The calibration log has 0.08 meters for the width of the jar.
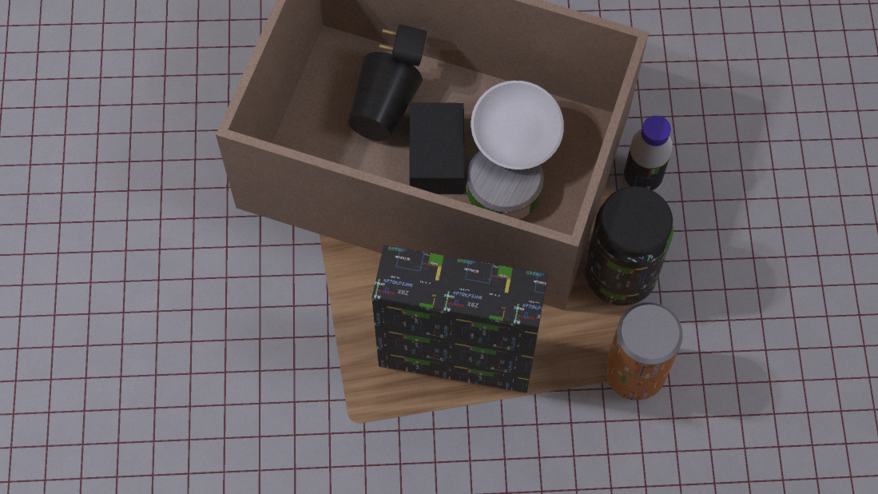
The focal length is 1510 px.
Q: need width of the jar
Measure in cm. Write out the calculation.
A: True size = 8.0 cm (your figure)
There's nothing to calculate: the width is 8.0 cm.
